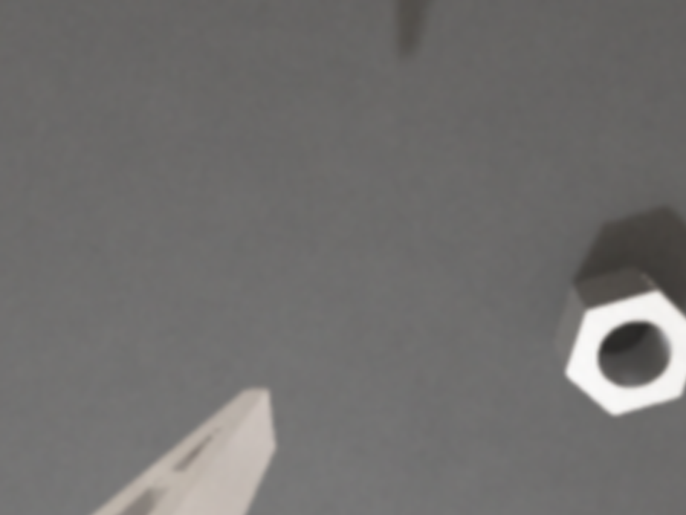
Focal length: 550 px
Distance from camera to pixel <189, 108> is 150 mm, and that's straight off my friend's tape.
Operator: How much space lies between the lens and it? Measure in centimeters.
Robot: 15 cm.
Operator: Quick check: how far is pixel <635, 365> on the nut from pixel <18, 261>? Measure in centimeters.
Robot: 17.1 cm.
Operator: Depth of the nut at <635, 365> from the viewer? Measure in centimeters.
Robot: 14.9 cm.
